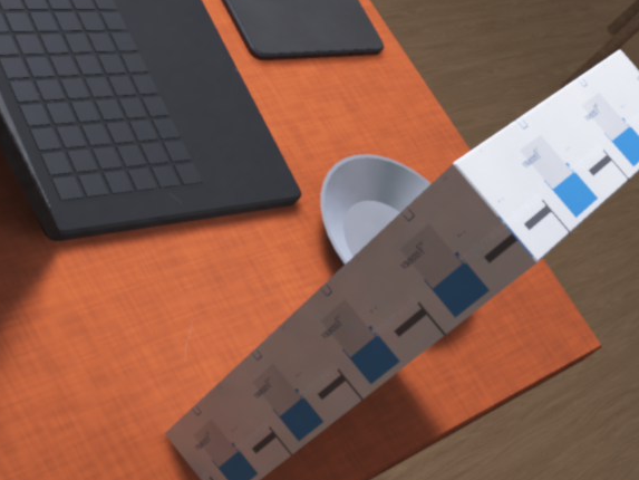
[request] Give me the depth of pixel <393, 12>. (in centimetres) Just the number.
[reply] 260.1
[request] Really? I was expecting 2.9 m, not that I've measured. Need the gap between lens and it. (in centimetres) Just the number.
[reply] 260.1
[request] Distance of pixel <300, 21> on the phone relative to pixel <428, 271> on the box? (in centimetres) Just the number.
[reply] 48.5
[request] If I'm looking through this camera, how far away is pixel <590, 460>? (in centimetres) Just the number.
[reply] 217.4
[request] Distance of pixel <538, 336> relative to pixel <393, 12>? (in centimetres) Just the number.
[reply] 174.1
